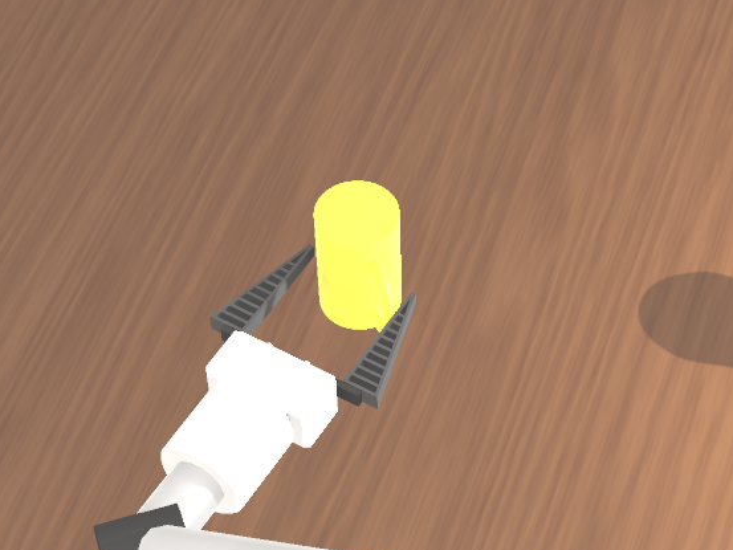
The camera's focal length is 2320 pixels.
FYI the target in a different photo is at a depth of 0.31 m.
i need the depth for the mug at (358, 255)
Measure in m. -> ~1.8 m
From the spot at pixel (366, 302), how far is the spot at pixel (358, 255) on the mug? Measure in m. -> ~0.06 m
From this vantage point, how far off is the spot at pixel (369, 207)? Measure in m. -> ~1.82 m
